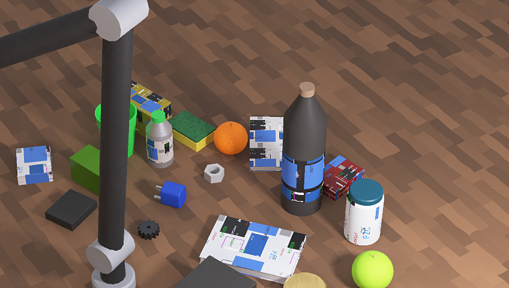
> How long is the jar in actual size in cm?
14 centimetres.
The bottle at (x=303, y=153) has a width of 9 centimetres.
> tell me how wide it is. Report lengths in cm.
9 centimetres.
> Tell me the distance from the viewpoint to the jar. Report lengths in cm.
242 centimetres.
